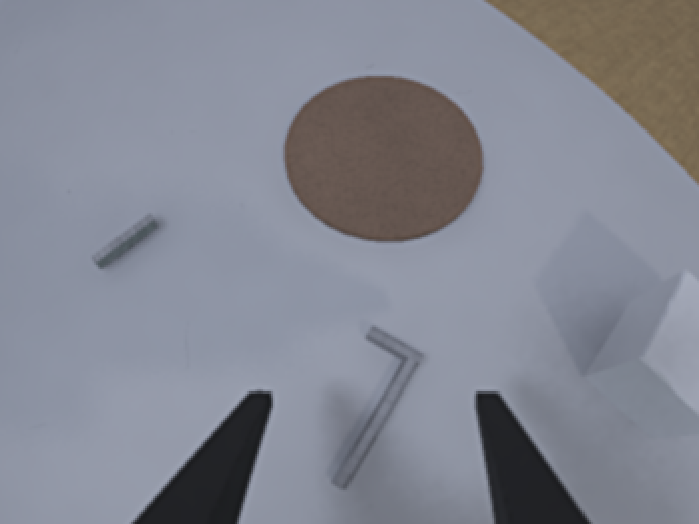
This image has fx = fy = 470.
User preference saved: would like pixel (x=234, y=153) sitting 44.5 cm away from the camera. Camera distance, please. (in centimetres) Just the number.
23.4
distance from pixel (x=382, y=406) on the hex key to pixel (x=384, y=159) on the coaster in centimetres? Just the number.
11.8
